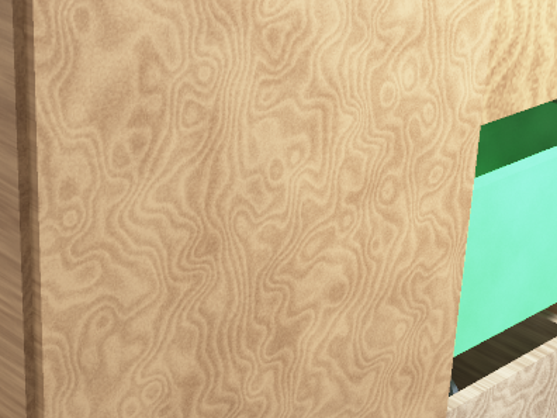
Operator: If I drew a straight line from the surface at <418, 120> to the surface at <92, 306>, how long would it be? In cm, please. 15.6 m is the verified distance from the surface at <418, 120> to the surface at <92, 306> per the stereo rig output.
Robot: 15.6 m can't be right. It looks like about 15.6 centimetres.
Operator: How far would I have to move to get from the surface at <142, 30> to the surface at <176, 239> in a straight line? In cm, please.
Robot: Around 7.5 centimetres.
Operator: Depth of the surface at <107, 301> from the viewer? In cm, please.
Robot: 43.9 centimetres, roughly.
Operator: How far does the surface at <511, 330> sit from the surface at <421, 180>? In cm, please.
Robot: Just about 24.1 centimetres.
